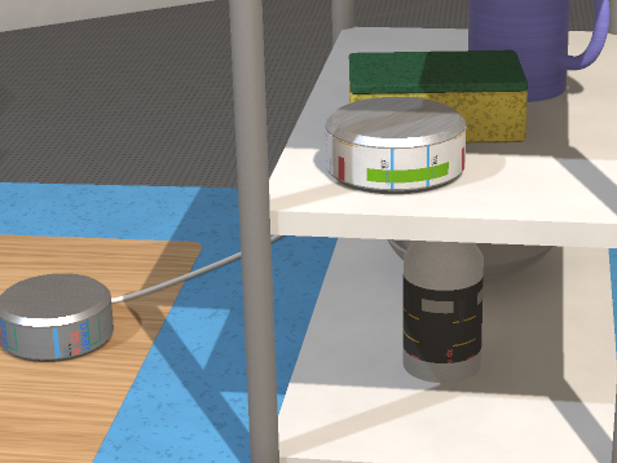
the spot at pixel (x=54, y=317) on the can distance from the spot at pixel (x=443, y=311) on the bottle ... 28.3 cm.
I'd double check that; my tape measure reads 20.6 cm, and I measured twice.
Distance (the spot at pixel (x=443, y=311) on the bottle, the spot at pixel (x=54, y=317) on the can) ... 20.6 cm.
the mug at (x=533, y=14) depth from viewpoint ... 72.8 cm.
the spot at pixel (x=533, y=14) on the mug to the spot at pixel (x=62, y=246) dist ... 34.6 cm.
